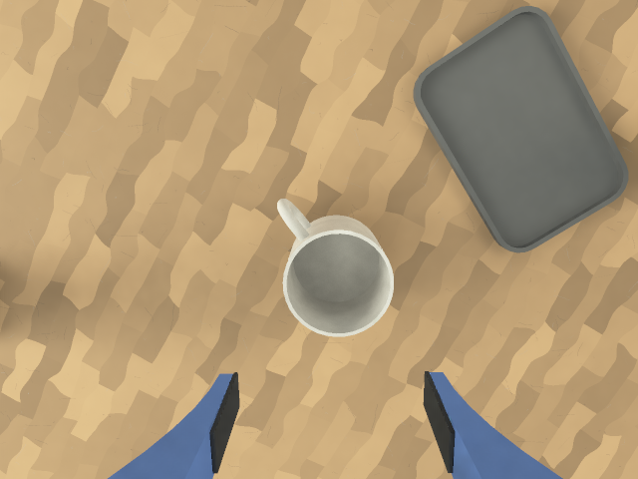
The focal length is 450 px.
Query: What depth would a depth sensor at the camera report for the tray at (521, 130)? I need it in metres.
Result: Maybe 0.414 m.
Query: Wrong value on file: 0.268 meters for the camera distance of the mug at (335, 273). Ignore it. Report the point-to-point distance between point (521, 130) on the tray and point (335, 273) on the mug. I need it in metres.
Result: My estimate is 0.219 m.
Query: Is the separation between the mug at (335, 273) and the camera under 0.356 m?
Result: No.
